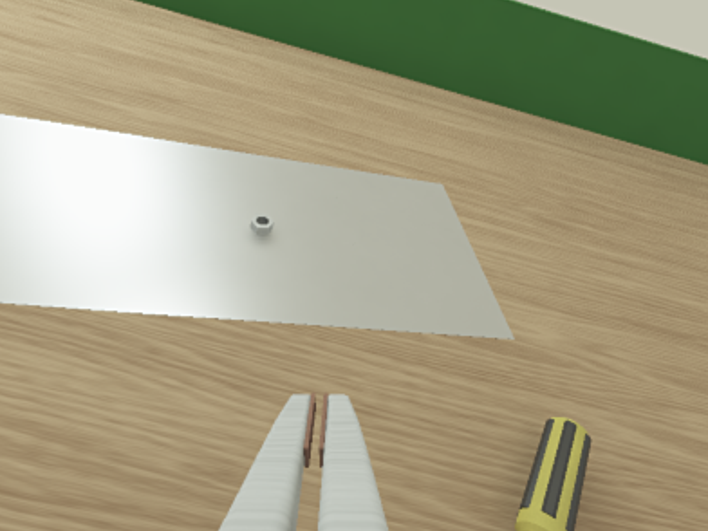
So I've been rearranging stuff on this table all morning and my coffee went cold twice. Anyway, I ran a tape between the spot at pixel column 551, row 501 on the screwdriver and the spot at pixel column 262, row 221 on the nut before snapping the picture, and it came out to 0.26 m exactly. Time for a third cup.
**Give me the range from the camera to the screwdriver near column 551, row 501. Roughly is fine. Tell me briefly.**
Depth: 0.2 m.

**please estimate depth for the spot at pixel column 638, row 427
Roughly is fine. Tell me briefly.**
0.28 m from the camera.

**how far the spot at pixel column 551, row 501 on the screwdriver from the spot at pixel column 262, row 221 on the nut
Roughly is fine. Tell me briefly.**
From what you told me, 0.26 m.

